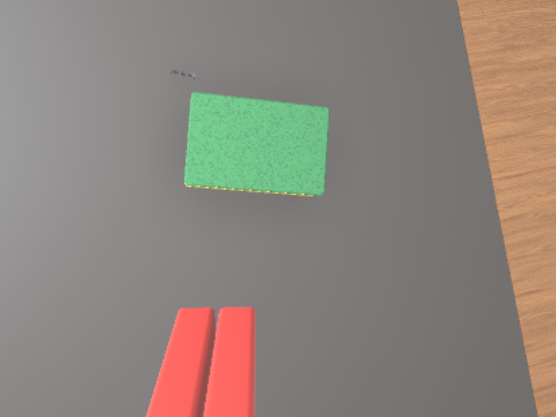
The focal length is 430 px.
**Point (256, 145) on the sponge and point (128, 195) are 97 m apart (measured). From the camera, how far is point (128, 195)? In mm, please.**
301 millimetres.

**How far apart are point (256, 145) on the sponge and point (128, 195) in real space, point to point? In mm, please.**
That 97 m doesn't fit this picture. I'd estimate 97 millimetres.

